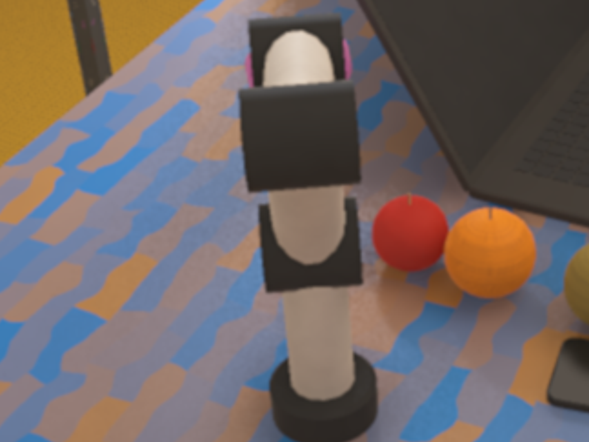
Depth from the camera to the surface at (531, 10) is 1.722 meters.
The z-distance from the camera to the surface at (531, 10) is 1.722 meters.
